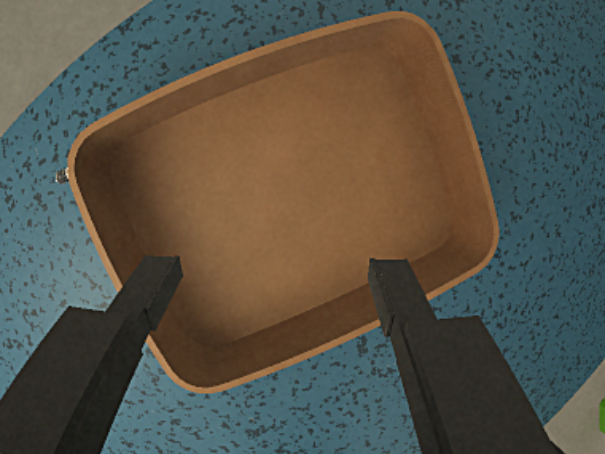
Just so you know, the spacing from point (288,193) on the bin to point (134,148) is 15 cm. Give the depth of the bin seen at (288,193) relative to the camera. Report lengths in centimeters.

about 30.5 cm

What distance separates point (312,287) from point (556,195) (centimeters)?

about 34.3 cm

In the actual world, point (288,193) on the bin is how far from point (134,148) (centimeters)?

15 cm

